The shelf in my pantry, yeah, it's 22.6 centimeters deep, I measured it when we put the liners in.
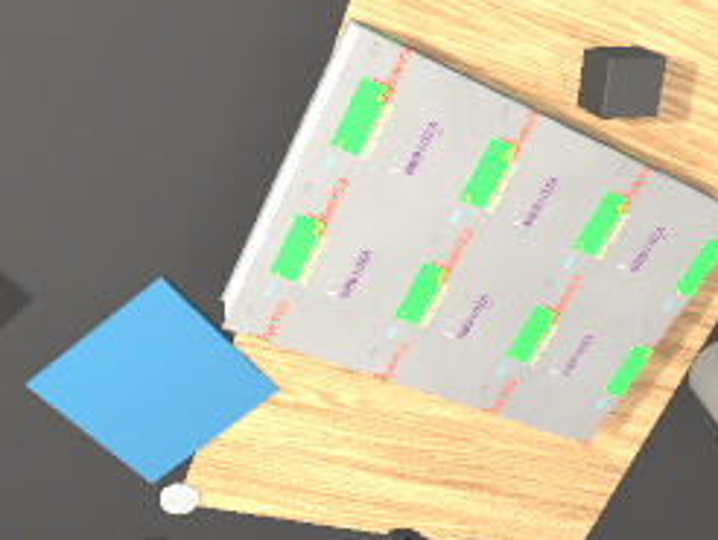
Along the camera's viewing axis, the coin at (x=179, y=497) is 47.7 centimeters out.
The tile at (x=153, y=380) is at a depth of 43.7 centimeters.
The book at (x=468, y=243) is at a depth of 40.1 centimeters.
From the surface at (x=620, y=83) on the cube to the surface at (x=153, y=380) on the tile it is 29.7 centimeters.
